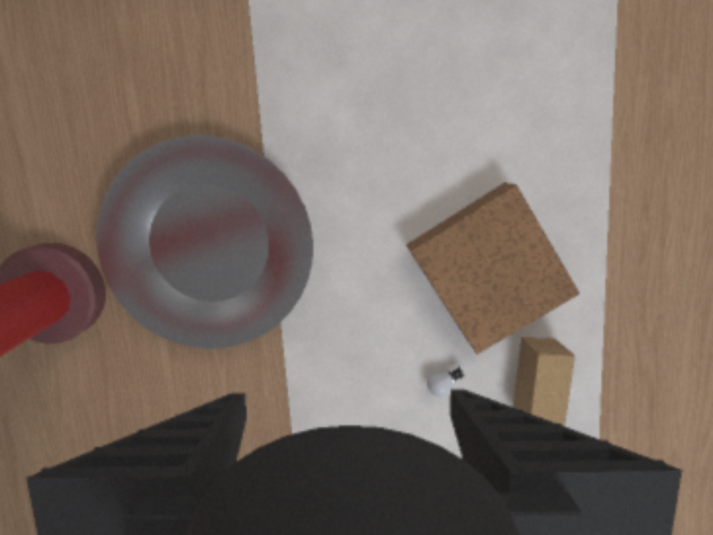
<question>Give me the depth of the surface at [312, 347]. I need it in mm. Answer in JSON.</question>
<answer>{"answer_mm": 418}</answer>
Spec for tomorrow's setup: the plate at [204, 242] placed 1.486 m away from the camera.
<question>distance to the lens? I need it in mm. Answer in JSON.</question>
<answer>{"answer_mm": 384}</answer>
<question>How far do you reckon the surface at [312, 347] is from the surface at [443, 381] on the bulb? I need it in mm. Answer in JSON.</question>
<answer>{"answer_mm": 124}</answer>
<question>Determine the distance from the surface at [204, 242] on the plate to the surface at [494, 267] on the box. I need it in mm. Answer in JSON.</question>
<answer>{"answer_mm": 253}</answer>
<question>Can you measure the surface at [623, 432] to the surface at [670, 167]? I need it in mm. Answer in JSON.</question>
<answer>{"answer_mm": 256}</answer>
